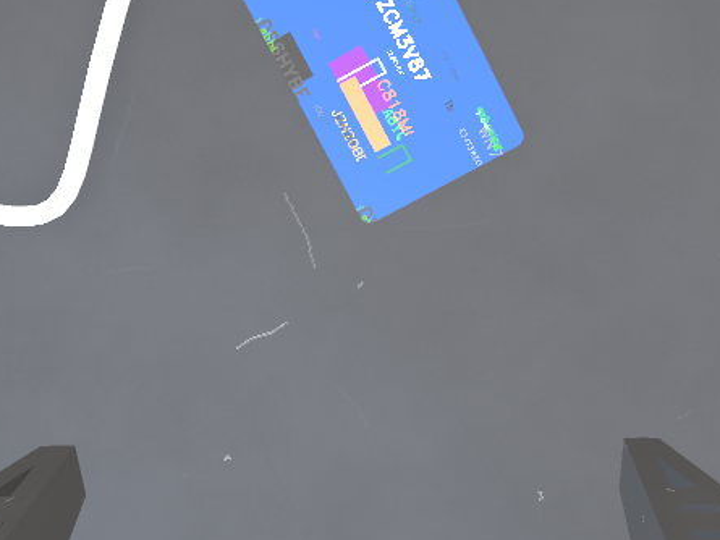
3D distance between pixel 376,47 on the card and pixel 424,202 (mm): 47
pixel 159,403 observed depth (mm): 308
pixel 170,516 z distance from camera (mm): 313
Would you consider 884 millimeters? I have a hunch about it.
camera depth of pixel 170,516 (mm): 313
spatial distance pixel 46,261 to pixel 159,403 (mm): 55
